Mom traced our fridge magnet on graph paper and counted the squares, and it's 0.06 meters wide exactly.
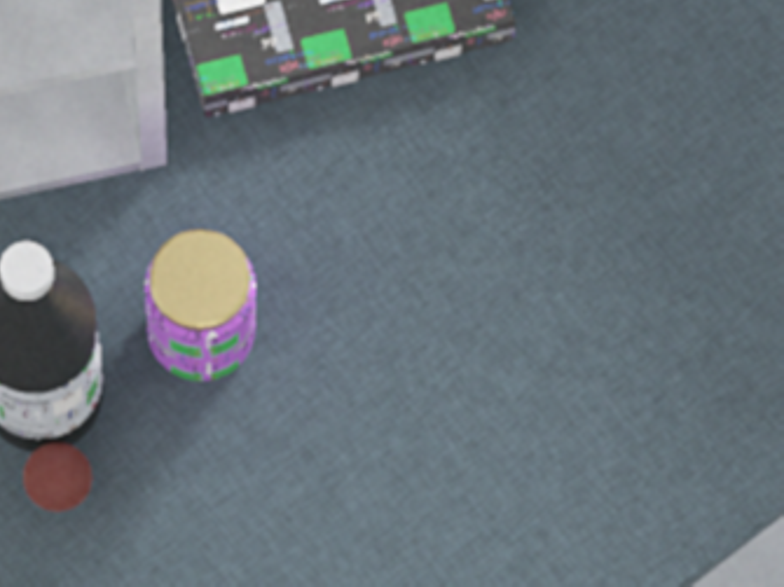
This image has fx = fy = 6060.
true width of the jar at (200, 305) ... 0.06 meters.
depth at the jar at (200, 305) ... 3.67 meters.
